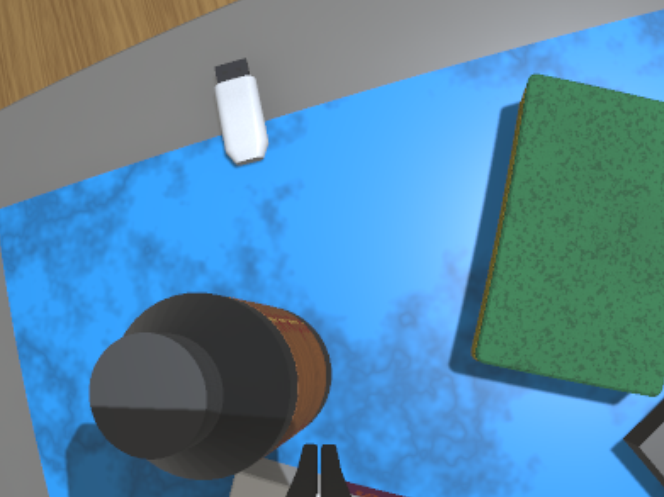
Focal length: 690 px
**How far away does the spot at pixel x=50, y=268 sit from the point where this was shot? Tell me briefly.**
Maybe 288 millimeters.

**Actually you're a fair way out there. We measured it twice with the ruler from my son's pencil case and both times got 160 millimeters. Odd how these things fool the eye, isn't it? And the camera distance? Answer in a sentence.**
The depth is 160 millimeters.

